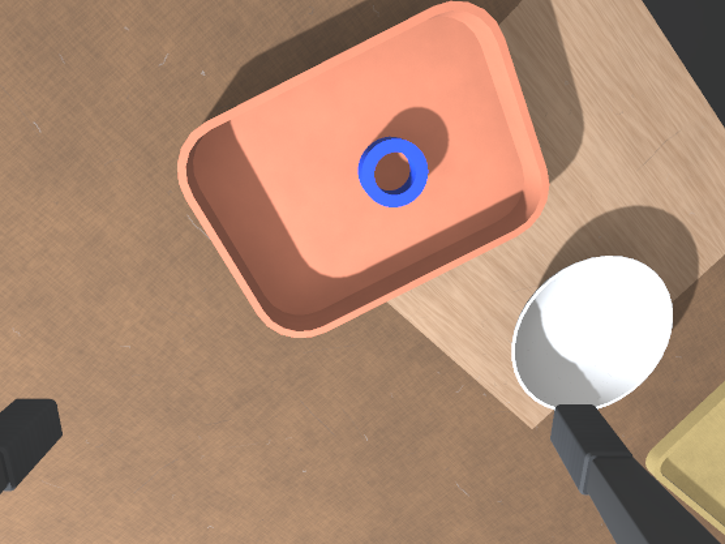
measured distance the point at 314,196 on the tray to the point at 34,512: 38 cm
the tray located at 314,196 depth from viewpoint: 41.7 cm
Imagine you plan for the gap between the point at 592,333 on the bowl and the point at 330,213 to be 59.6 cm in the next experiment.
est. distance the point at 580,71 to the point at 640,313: 22.5 cm
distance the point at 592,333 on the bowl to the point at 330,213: 27.4 cm
